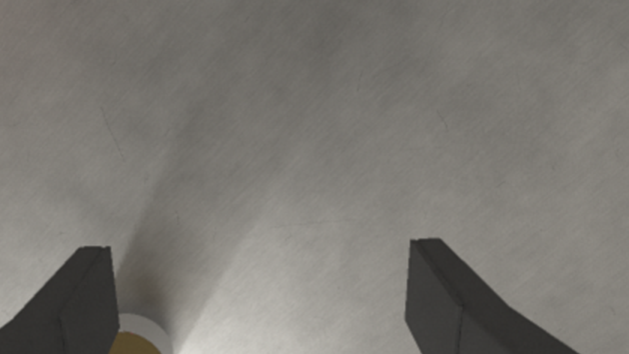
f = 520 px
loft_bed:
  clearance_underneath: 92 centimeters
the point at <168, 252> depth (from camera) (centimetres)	24.7
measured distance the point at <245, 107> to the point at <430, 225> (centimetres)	10.3
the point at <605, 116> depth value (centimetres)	24
